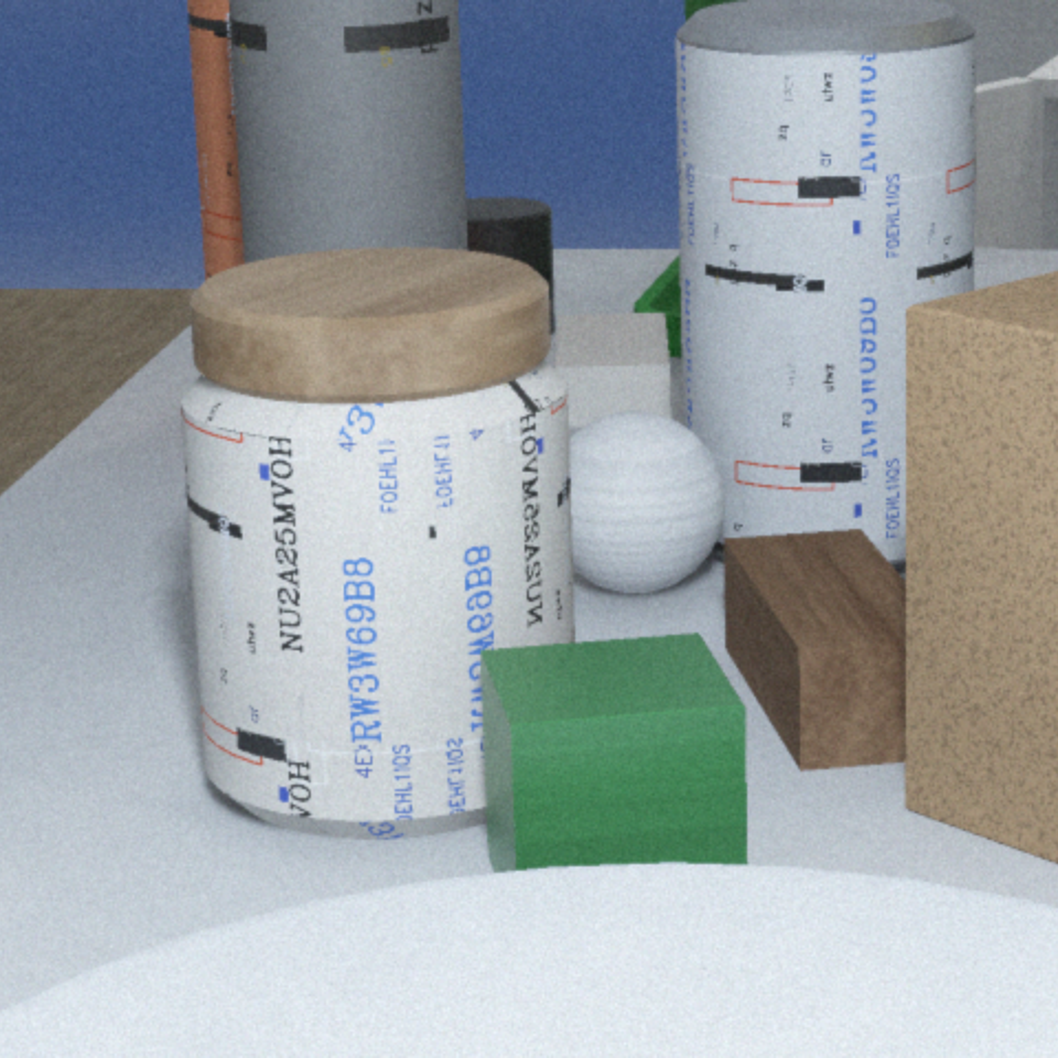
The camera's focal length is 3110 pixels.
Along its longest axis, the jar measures 0.11 m.
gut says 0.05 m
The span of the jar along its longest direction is 0.11 m.
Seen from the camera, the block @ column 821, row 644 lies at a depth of 0.57 m.
